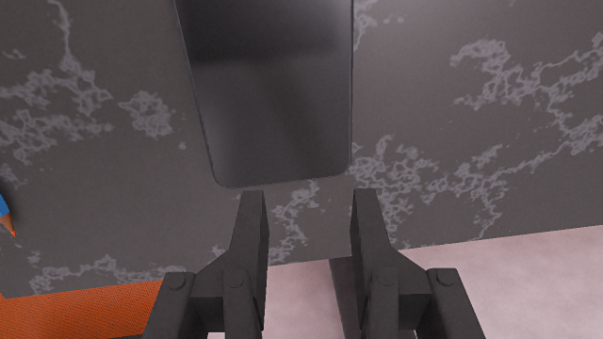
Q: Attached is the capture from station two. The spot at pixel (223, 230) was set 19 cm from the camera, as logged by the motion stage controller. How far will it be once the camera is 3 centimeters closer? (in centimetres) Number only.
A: 16
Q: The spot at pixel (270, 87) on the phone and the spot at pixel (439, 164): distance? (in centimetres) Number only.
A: 8.3
